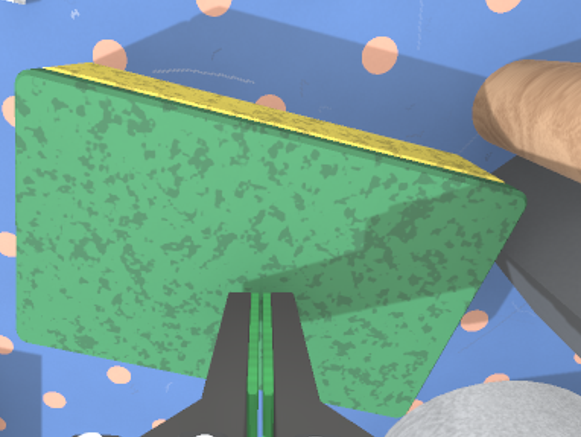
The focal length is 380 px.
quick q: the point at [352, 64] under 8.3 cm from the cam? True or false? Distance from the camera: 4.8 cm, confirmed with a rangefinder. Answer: true
